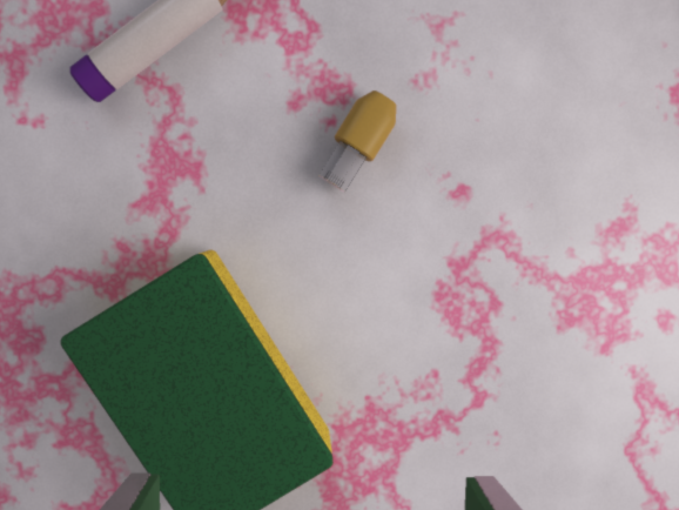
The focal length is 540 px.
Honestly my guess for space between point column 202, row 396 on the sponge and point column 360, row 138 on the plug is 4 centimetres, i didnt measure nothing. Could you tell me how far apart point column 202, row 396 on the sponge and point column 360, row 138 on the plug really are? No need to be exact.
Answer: The distance is about 11 centimetres.
